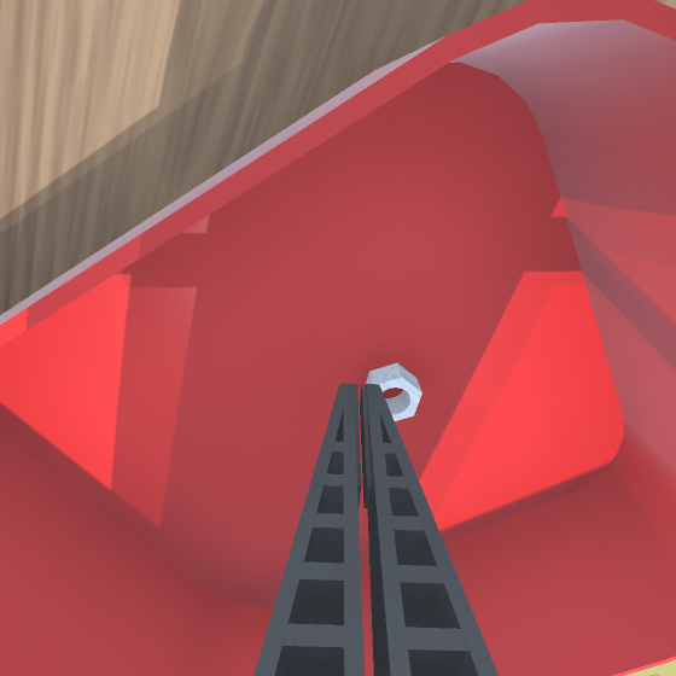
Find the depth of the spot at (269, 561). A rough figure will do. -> Roughly 18 cm.
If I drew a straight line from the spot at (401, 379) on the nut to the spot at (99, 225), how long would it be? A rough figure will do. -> Roughly 9 cm.
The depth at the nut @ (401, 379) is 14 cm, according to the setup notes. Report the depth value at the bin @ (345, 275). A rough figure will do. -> Roughly 13 cm.
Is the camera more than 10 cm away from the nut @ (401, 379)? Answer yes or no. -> Yes.
